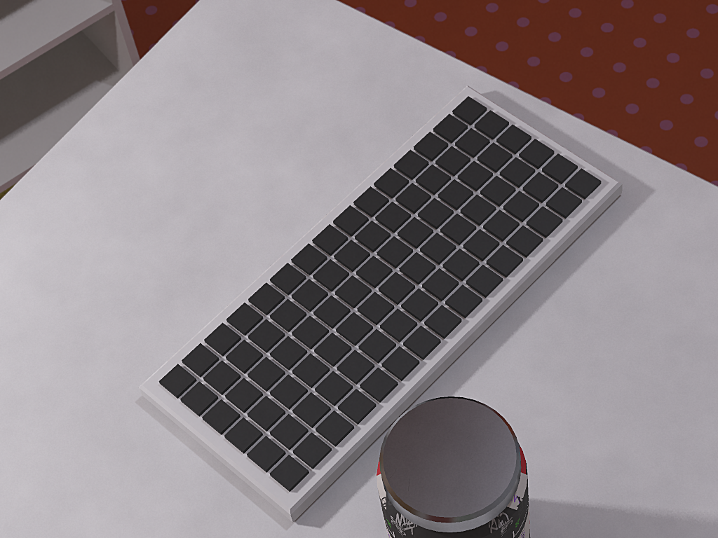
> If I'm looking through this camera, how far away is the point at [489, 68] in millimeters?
2187
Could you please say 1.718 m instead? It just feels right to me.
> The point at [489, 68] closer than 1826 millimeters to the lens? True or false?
false
